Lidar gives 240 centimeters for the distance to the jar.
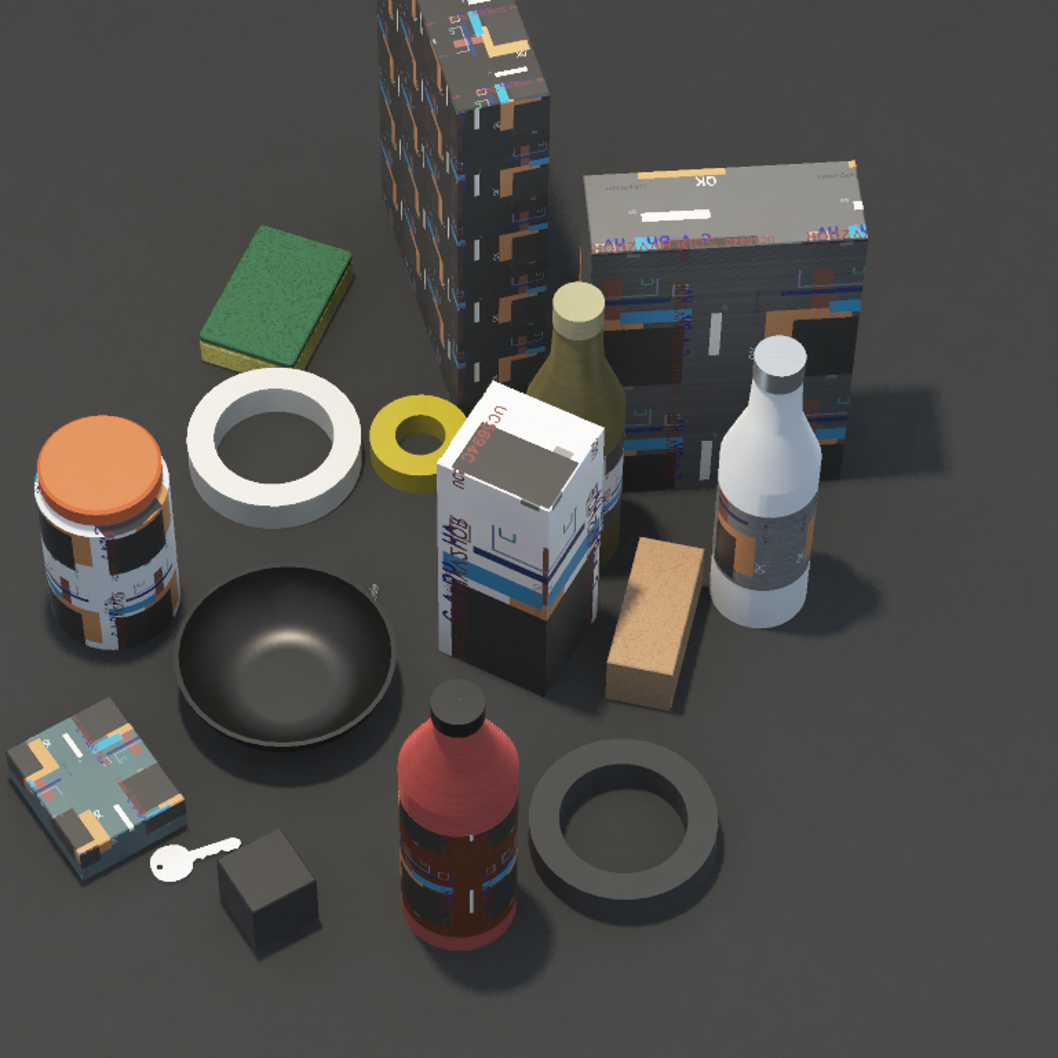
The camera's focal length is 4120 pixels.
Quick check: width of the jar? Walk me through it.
Distance = 240.0 cm, as given
Edge pixels: (42, 539), (172, 526)
Size in pixels = sqrt((172 - 42)^2 + (539 - 526)^2) = 131 px
True size = distance * size in pixels / focal length = 240.0 * 131 / 4120 = 7.6 cm
